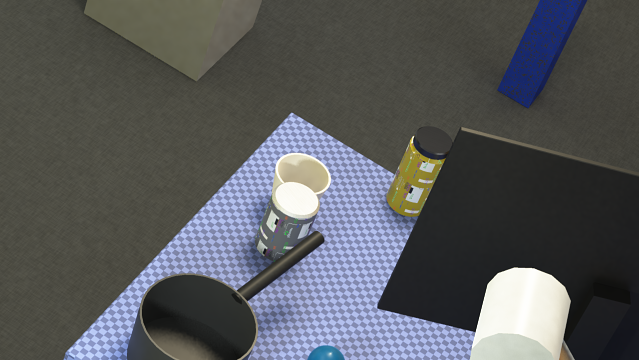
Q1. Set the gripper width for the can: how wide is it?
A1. 0.07 m

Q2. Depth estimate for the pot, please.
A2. 2.87 m

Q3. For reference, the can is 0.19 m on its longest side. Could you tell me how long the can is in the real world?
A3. 0.19 m

